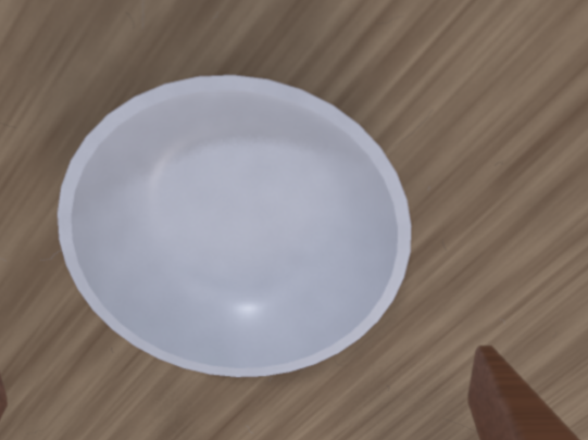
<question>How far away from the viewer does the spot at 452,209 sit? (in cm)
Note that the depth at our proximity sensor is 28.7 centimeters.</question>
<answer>roughly 16.9 centimeters</answer>
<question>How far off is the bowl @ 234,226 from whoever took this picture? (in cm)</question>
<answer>roughly 16.8 centimeters</answer>
